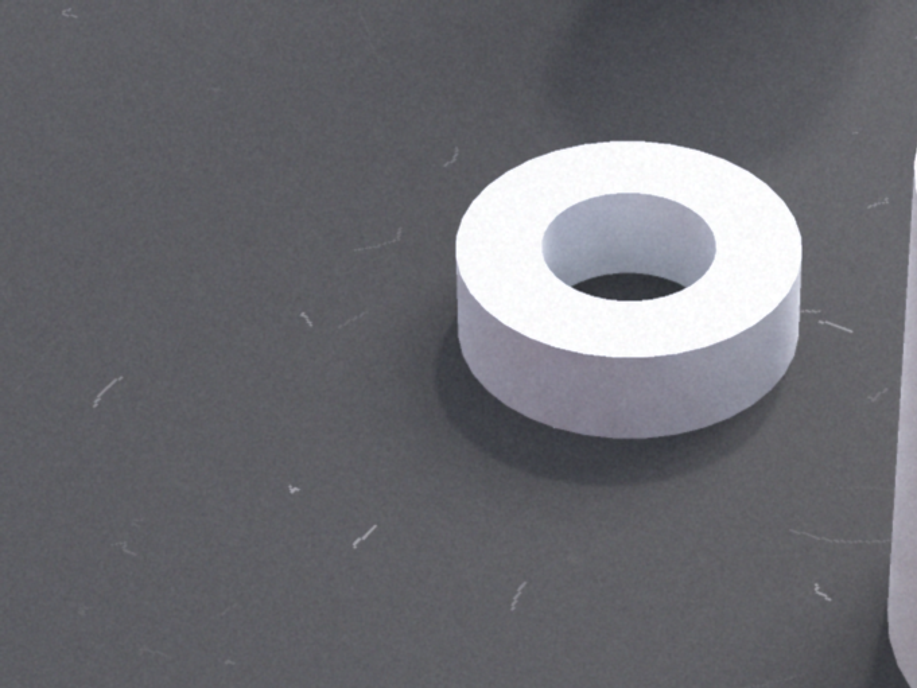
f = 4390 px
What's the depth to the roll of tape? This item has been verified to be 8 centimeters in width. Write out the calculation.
True size ≈ 8.0 cm (as stated)
Opposite edges: (458, 290), (799, 290)
Apparent size = 799 - 458 = 341 px
Distance from the camera = focal length · true size / apparent size = 4390 · 8.0 / 341 = 103.0 cm
